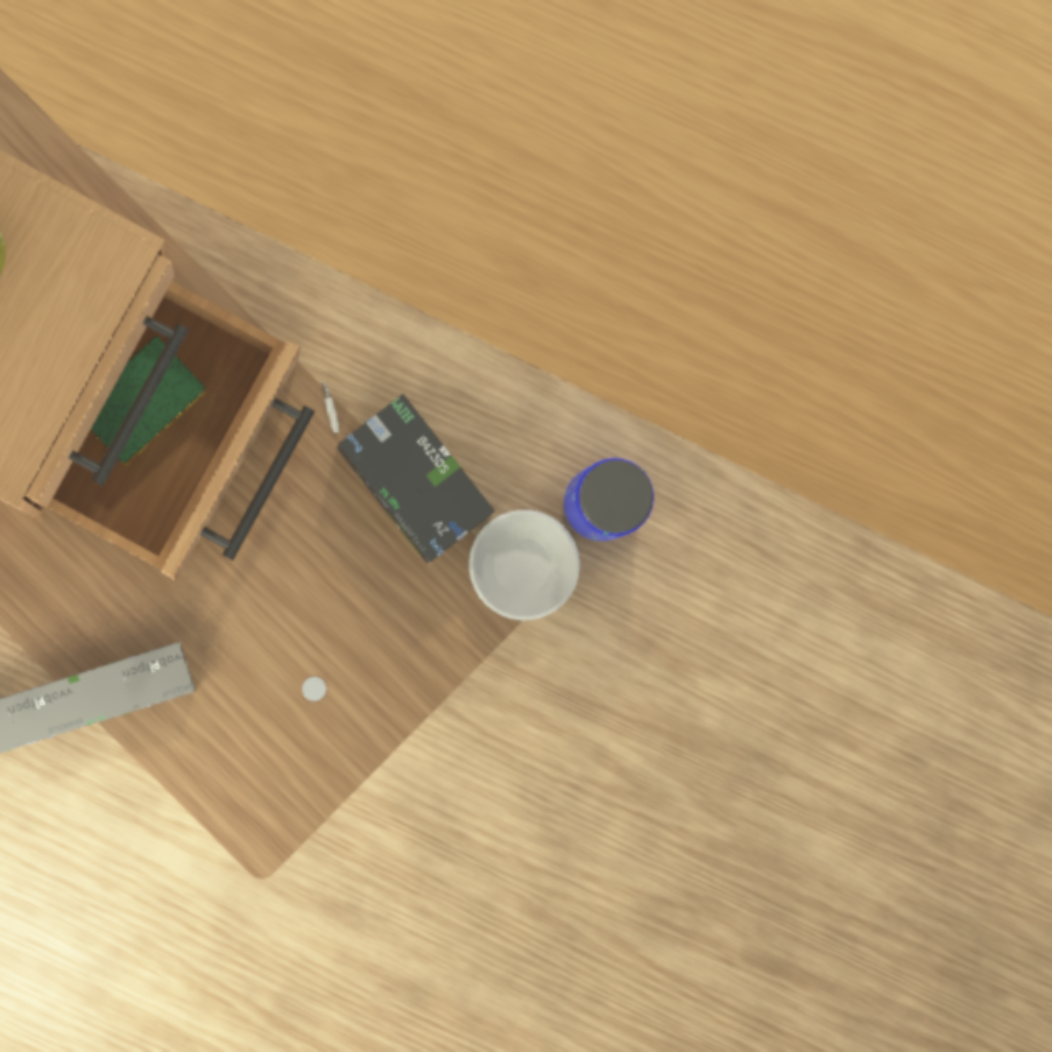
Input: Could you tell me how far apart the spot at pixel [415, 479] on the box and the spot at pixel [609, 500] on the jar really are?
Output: Estimated: 0.6 ft.
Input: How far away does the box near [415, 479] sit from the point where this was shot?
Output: Its depth is about 10.3 ft.
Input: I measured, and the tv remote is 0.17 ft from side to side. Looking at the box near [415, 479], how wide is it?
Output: It measures about 0.2 ft.
